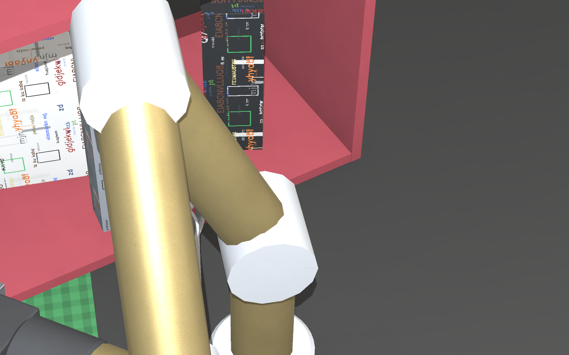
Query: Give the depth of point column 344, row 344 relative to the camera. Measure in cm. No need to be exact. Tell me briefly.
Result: Around 119 cm.
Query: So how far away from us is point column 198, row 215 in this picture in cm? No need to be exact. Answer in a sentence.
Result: The camera is 124 cm from point column 198, row 215.
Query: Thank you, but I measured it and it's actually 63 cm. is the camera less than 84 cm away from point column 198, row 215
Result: yep
